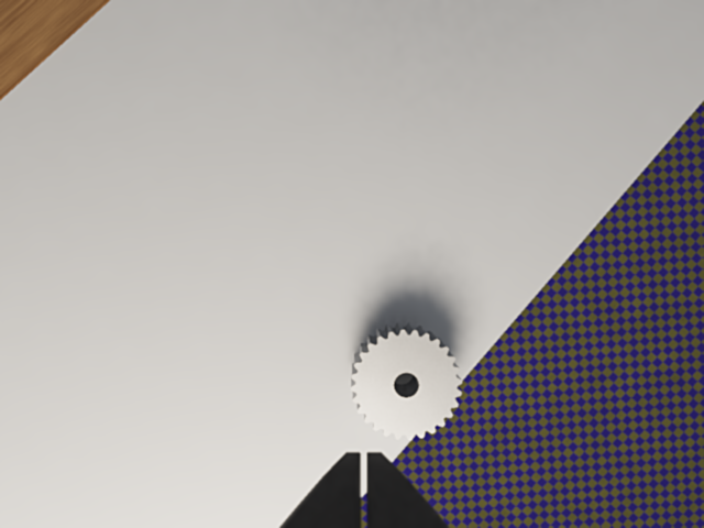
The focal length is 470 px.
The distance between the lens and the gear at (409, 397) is 214 mm.
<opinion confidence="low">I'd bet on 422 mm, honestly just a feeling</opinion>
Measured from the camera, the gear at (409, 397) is 214 mm away.
